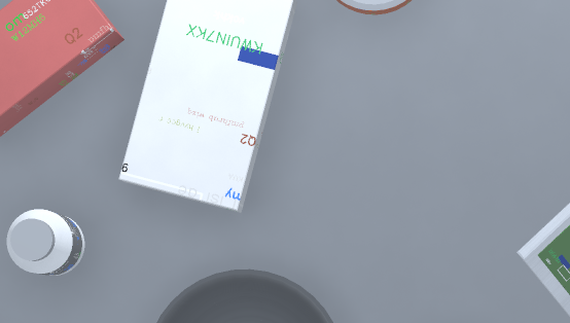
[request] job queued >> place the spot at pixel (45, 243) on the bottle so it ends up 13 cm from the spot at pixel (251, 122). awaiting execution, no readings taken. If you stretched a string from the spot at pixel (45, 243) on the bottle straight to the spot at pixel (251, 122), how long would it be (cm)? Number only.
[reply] 18
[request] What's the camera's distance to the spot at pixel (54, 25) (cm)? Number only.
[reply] 197
